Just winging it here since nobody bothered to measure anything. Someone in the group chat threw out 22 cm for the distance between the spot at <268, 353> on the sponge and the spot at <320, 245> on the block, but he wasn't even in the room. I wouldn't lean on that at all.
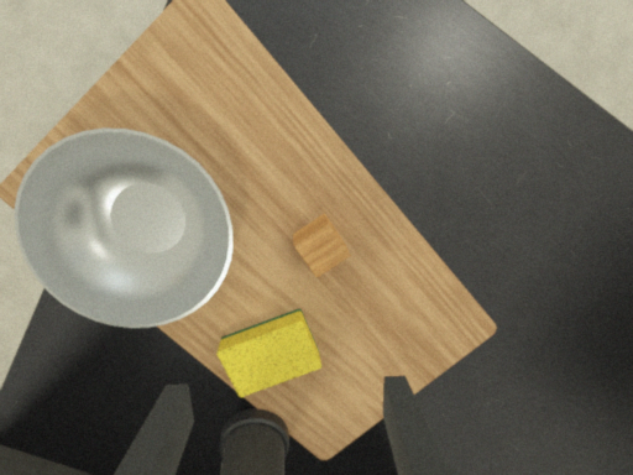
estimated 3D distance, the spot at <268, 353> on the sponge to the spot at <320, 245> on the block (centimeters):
14.4
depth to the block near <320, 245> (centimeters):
40
